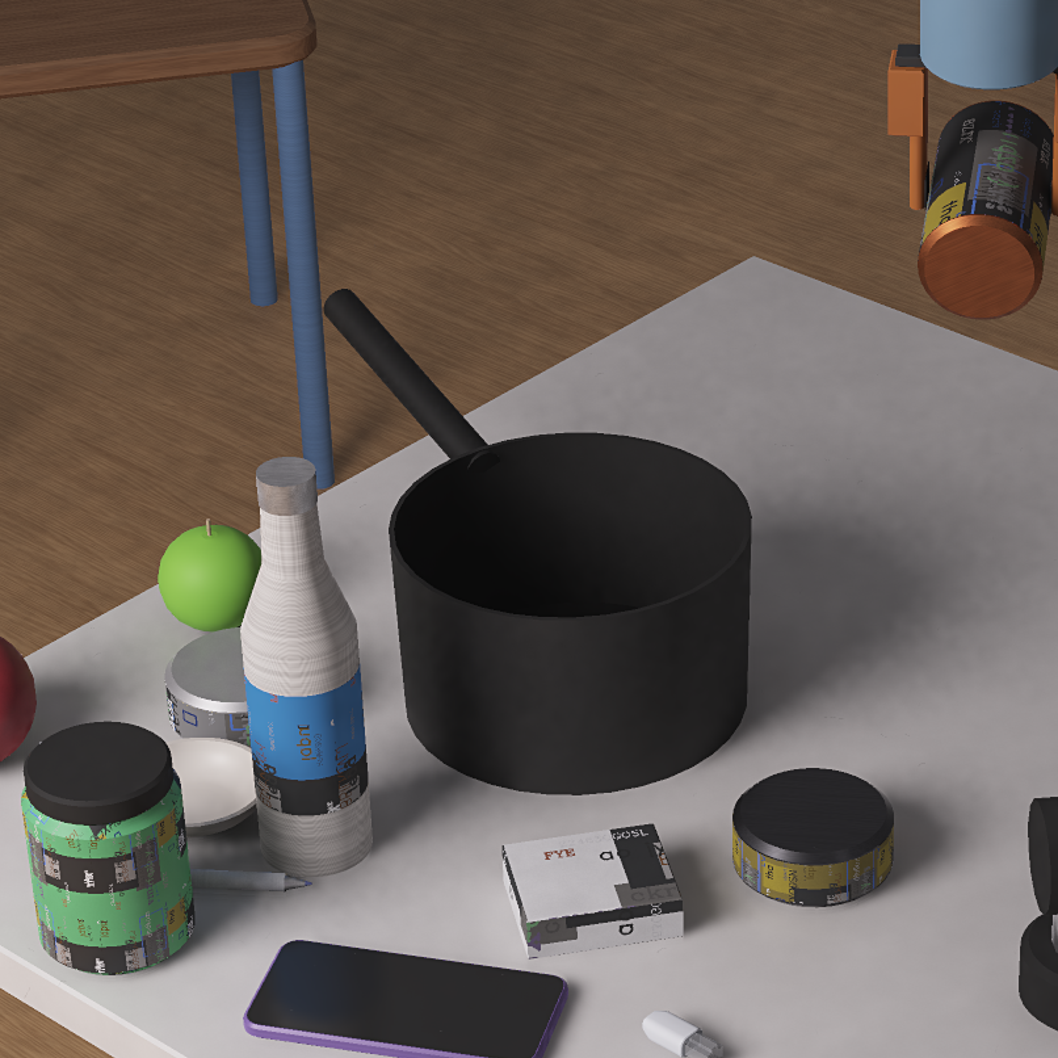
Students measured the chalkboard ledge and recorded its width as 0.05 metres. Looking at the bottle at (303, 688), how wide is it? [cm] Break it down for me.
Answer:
Depth ≈ 192.8 cm
Endpoints: (244, 672), (359, 661)
Apparent size = √((359 − 244)² + (672 − 661)²) = 116 px
Focal length ≈ 3740 px
Actual size = depth × apparent size / focal length = 192.8 × 116 / 3740 = 6.0 cm
